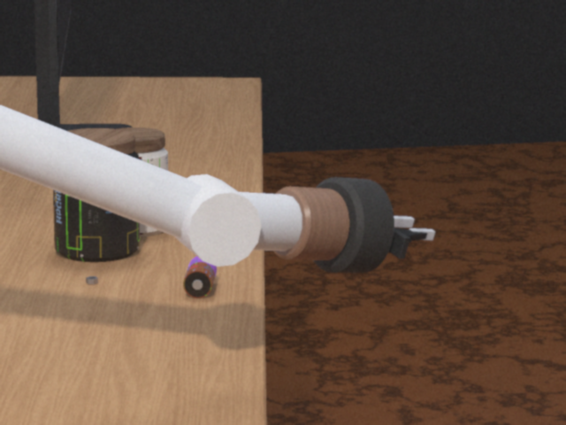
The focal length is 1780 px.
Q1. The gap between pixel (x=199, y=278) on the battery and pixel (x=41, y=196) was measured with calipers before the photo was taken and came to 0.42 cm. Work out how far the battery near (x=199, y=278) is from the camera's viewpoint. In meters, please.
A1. 1.57 m.

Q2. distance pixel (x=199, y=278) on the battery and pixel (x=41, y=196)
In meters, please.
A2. About 0.42 m, going by the photo. Is 0.42 cm a typo?

